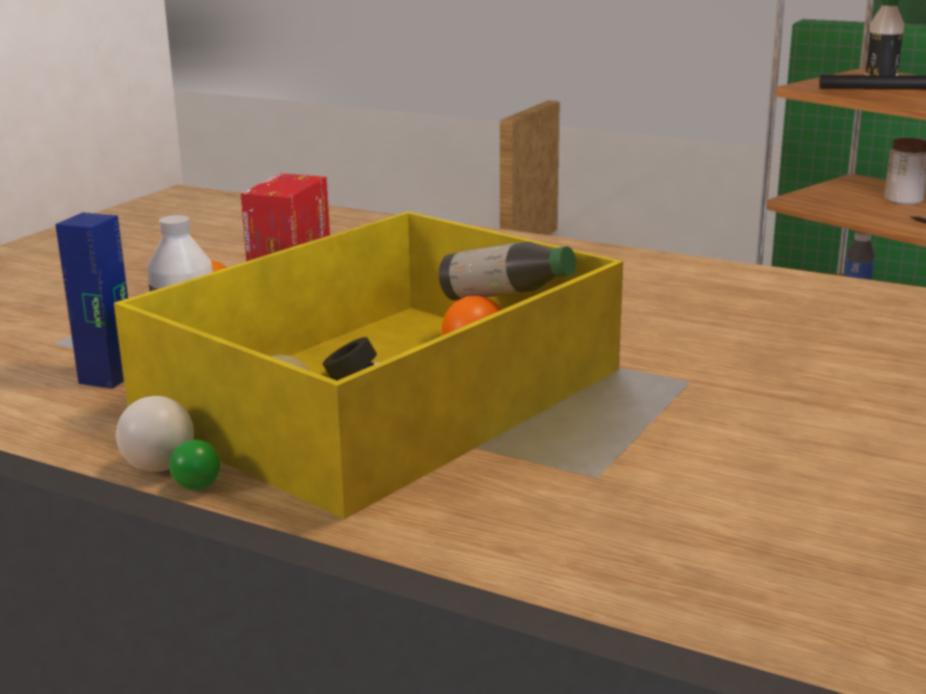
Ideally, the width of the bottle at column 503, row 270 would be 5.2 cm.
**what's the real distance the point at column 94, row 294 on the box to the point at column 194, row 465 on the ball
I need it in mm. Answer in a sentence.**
Taking depth into account, the point at column 94, row 294 on the box and the point at column 194, row 465 on the ball are 280 mm apart.

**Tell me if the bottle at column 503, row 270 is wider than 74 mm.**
no

